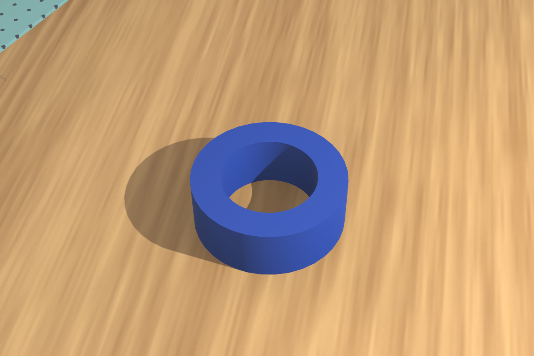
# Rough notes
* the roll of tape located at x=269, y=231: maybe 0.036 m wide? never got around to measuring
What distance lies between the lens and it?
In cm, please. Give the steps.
Physical size ≈ 4.9 cm
Edges: (192, 198), (346, 198)
Apparent size = 346 - 192 = 154 px
Focal length ≈ 830 px
Depth = focal length · physical size / apparent size = 830 · 4.9 / 154 = 26.4 cm
